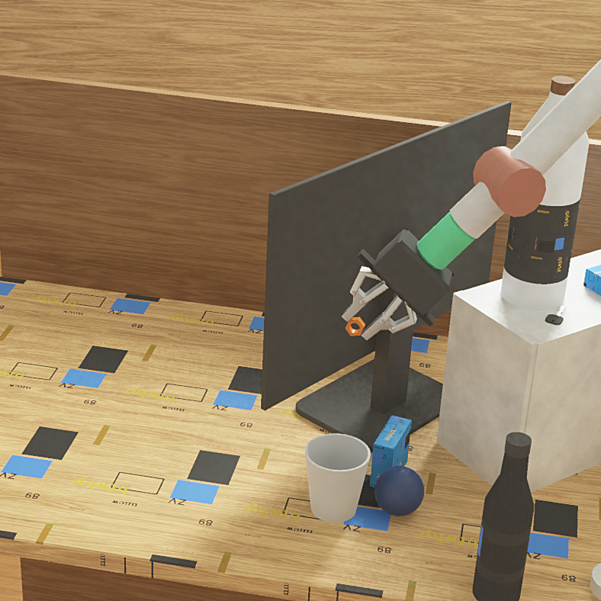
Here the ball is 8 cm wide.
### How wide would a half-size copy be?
It works out to 4 cm.

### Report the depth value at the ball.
223 cm from the camera.

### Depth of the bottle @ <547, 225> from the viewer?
Depth: 222 cm.

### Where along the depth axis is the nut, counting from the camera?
The depth is 197 cm.

